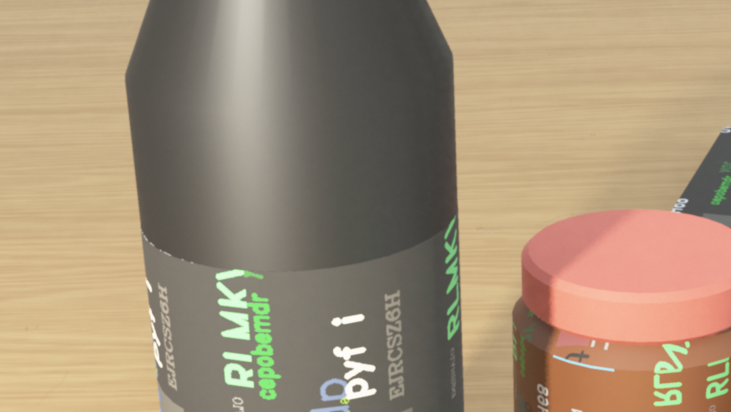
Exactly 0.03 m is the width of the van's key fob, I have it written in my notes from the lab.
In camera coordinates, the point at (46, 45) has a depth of 1.15 m.
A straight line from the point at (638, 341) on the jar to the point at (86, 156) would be 0.55 m long.
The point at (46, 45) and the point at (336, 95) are 0.86 m apart.
